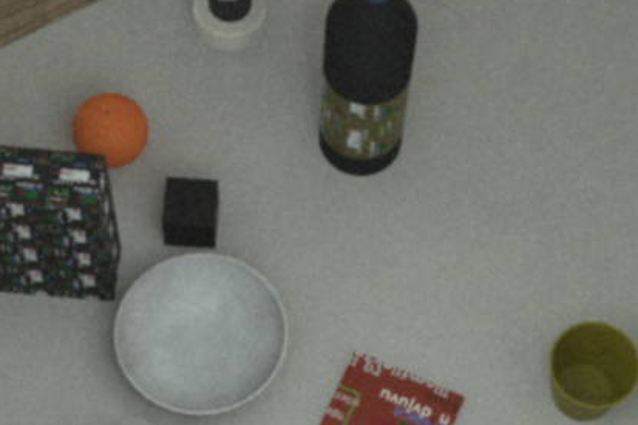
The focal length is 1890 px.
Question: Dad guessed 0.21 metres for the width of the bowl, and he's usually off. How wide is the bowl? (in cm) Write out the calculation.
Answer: Depth ≈ 186.9 cm
Opposite edges: (115, 334), (286, 334)
Size in pixels = 286 - 115 = 171 px
True size = depth · size in pixels / focal length = 186.9 · 171 / 1890 = 16.9 cm
